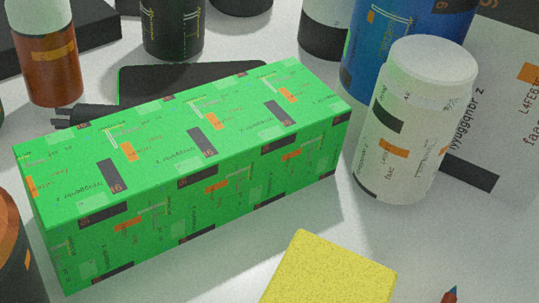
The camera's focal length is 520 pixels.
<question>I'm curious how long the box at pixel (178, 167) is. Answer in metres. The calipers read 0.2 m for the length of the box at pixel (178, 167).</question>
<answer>0.2 m</answer>
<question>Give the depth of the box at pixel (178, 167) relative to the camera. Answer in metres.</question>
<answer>approximately 0.294 m</answer>
